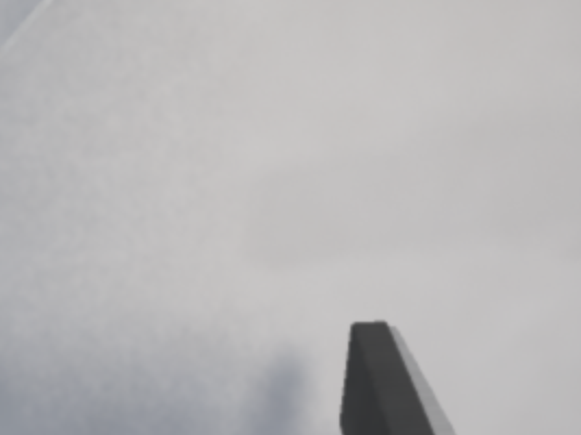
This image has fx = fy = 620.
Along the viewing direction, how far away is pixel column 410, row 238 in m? 0.146
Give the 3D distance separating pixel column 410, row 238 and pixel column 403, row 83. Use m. 0.037
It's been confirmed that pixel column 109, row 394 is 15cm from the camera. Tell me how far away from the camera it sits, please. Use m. 0.15
